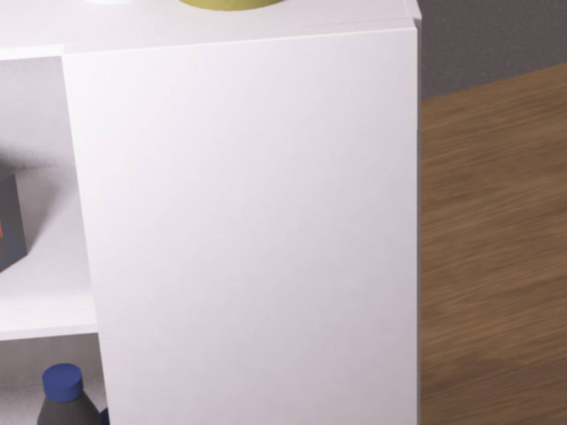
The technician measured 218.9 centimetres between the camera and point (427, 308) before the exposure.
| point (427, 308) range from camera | 218.9 centimetres |
